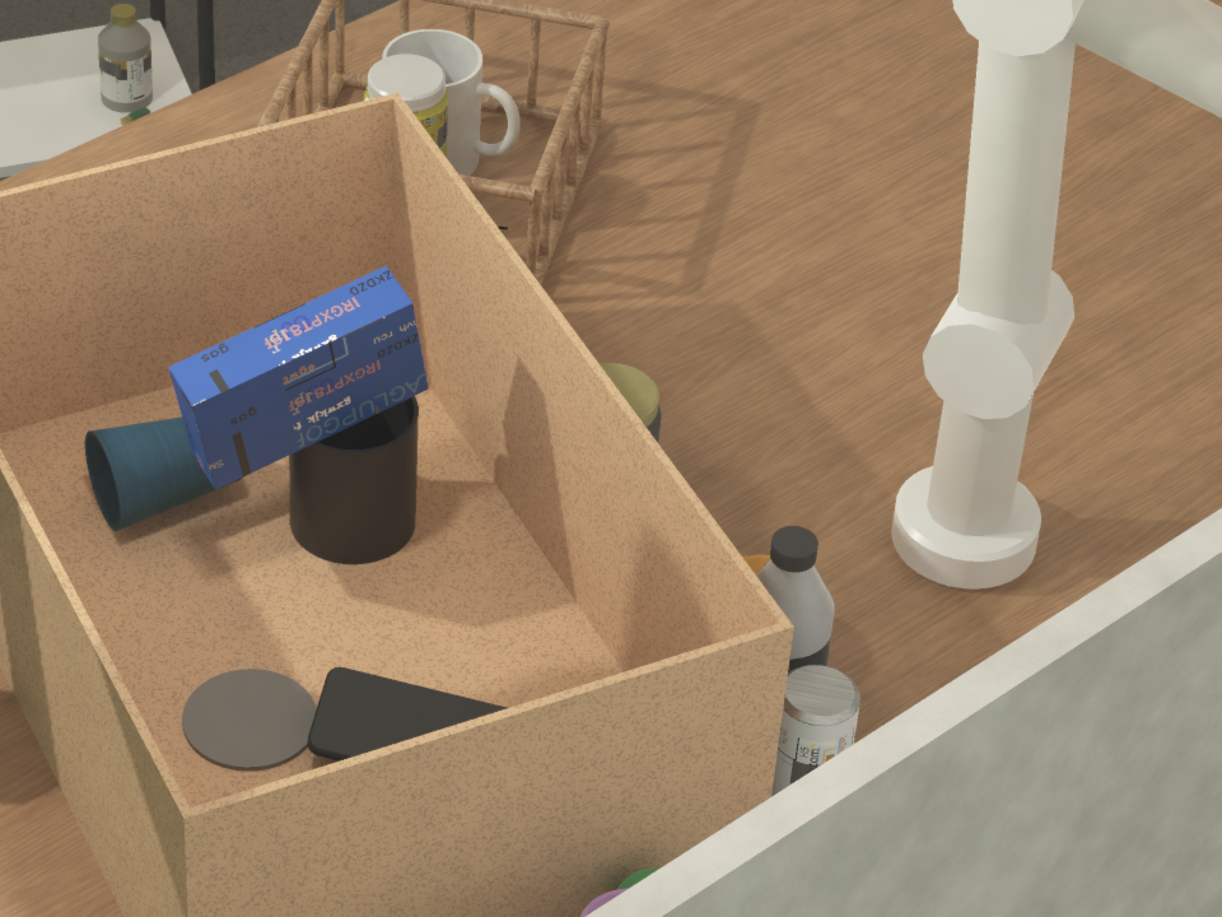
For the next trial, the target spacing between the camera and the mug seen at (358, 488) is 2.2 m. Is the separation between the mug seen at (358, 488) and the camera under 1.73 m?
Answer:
Nope
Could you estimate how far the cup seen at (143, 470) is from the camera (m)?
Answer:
Approximately 2.4 m.
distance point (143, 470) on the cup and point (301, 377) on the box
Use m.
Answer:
It's about 0.17 m.
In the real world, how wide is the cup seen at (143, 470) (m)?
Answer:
Just about 0.07 m.
